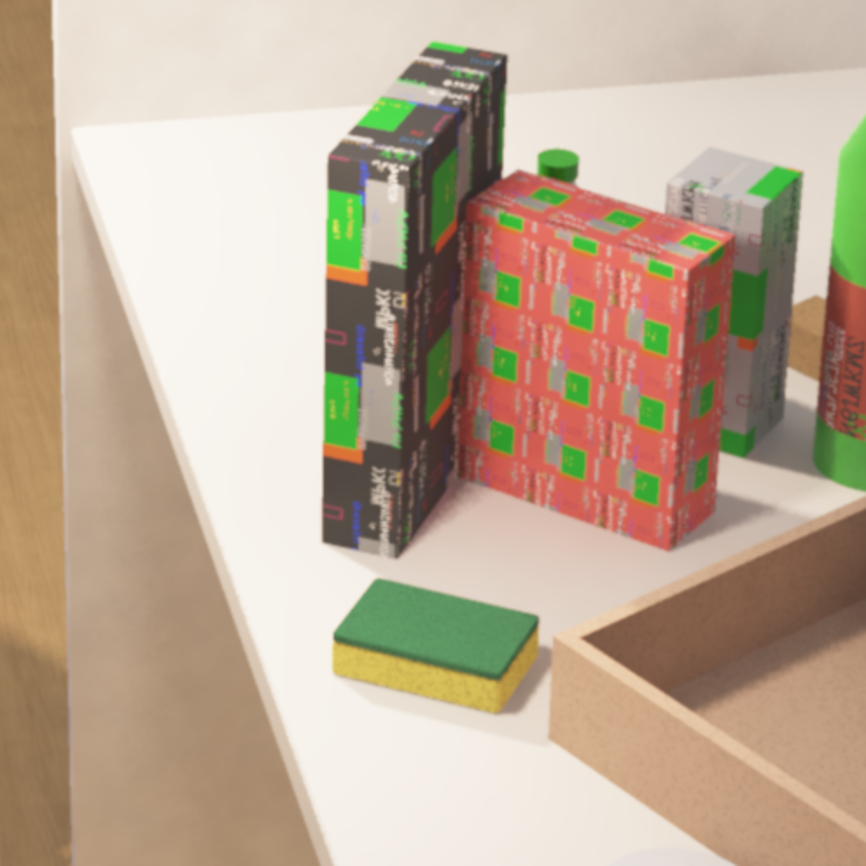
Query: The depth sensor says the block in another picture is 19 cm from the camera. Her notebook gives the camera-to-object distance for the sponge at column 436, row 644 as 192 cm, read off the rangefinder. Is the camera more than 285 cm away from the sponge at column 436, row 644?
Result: nope
